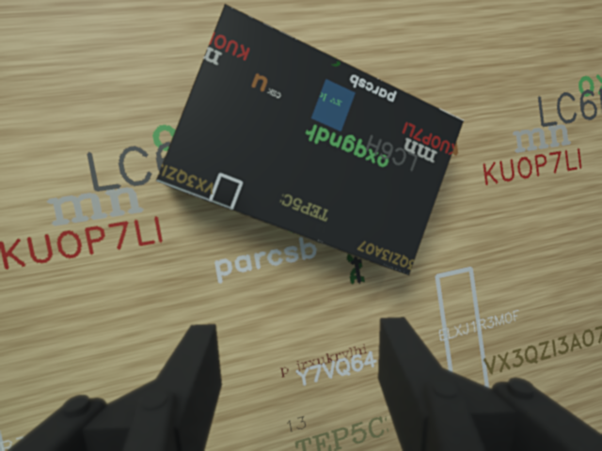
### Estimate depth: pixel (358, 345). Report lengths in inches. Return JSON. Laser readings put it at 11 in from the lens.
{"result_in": 11}

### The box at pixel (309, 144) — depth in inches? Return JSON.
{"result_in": 9}

